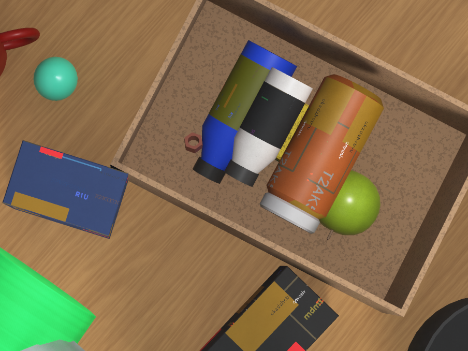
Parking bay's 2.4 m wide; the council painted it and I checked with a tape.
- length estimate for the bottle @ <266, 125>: 0.11 m
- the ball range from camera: 1.54 m
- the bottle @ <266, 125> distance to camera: 1.46 m
